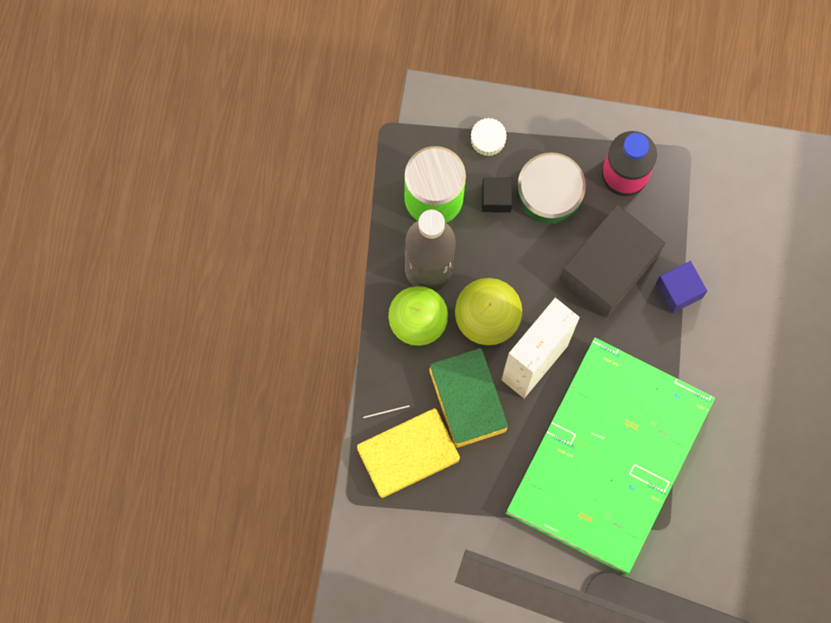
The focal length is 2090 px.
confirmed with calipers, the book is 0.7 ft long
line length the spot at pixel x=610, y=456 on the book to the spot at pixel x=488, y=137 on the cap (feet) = 1.2
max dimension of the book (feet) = 0.7
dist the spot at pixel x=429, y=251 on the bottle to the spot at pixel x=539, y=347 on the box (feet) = 0.5
